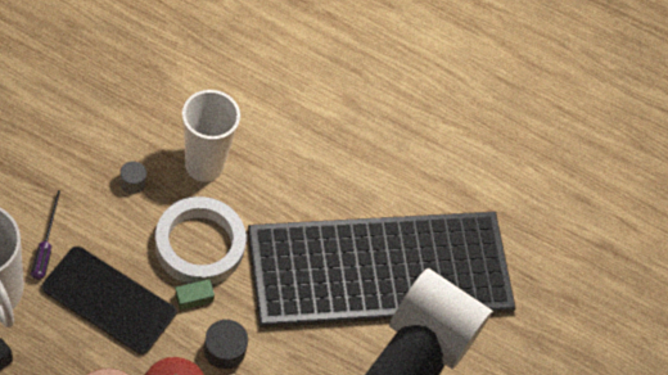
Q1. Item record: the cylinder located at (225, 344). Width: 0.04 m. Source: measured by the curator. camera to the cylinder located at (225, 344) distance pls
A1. about 1.53 m

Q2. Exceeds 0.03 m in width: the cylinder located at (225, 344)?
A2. yes

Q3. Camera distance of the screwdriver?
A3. about 1.57 m

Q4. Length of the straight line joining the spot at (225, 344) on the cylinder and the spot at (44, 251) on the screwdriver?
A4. about 0.2 m

